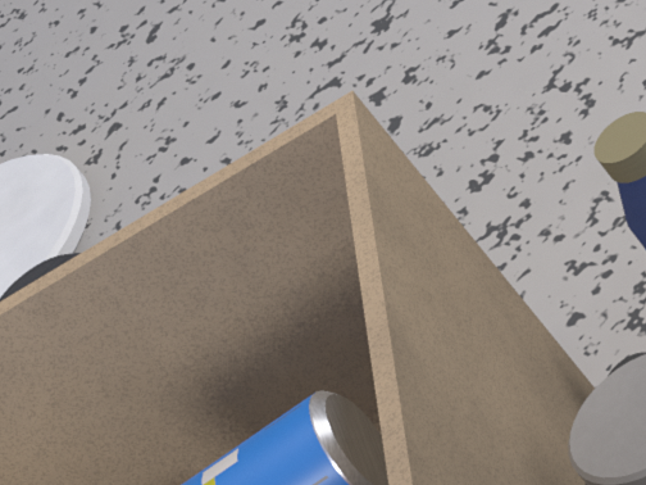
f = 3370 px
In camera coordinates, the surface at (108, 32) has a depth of 2.09 meters.
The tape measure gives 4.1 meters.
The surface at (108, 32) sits 4.1 meters from the camera.
